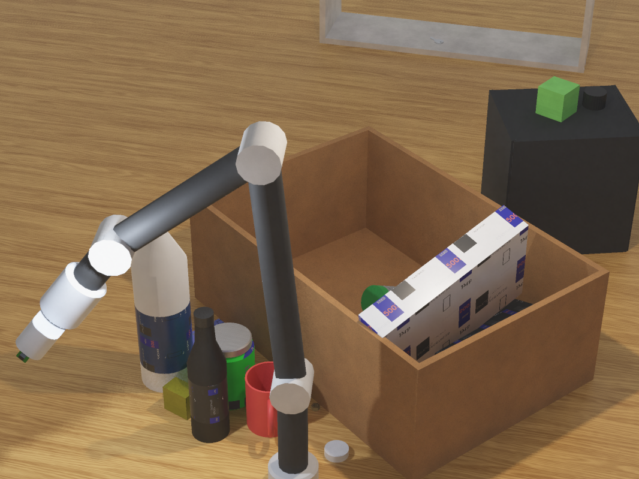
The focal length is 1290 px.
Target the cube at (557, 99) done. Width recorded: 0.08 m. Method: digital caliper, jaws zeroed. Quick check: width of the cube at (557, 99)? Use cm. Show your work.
Physical size = 8.0 cm (your figure)
There's nothing to calculate: the width is 8.0 cm.
